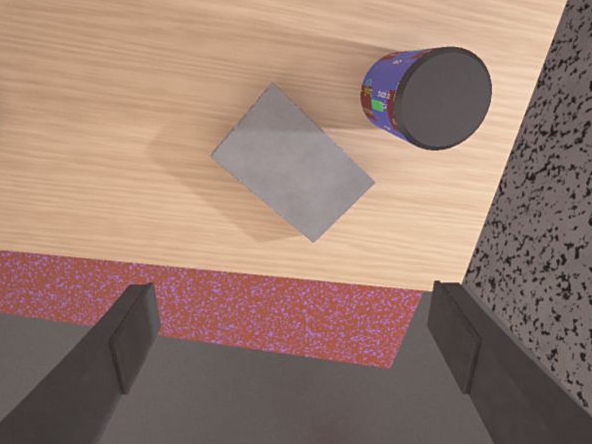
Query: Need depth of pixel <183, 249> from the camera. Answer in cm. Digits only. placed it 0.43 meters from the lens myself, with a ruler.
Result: 43
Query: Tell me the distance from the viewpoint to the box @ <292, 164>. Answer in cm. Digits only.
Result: 37.7
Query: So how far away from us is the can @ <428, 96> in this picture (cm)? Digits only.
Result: 28.1
